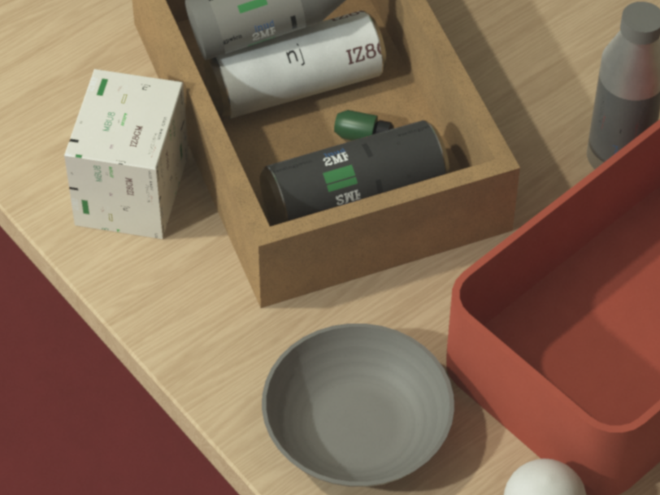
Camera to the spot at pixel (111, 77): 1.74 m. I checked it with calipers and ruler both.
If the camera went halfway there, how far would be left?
That would be 0.87 m.
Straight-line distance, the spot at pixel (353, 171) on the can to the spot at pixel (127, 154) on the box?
It comes to 0.18 m.
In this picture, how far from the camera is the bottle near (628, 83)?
The depth is 1.7 m.
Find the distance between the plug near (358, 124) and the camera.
It's 1.8 m away.
